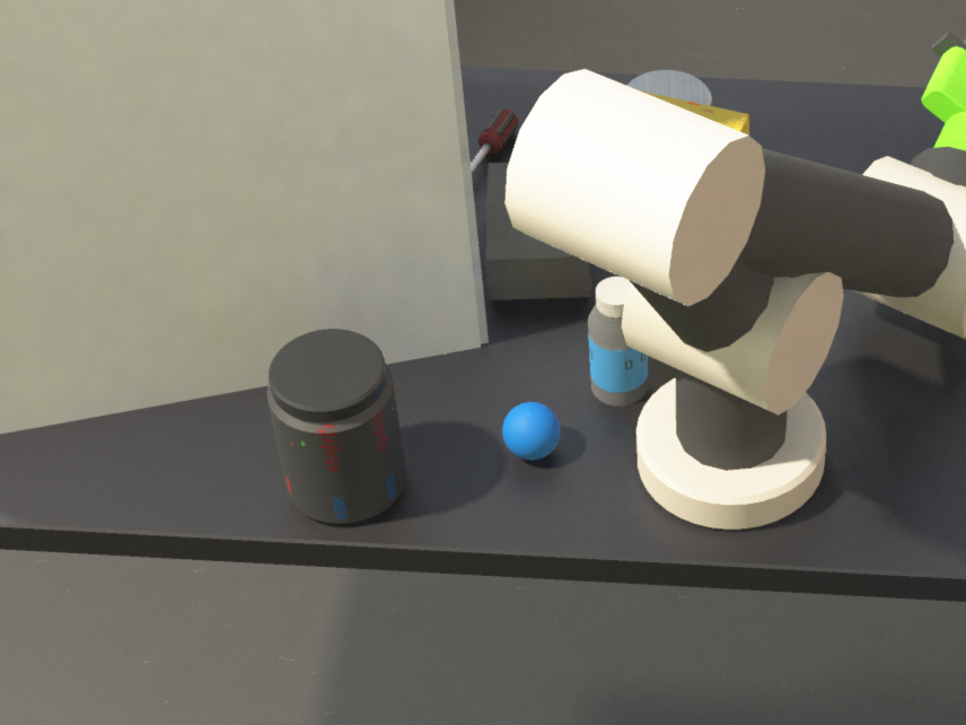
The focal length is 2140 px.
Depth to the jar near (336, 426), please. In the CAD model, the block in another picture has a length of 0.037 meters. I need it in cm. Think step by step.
Physical size: about 14.0 cm
Endpoints: (320, 329), (350, 521)
Size in the image = sqrt((350 - 320)^2 + (521 - 329)^2) = 194 px
Distance from the camera = focal length * physical size / size in the image = 2140 * 14.0 / 194 = 154.4 cm
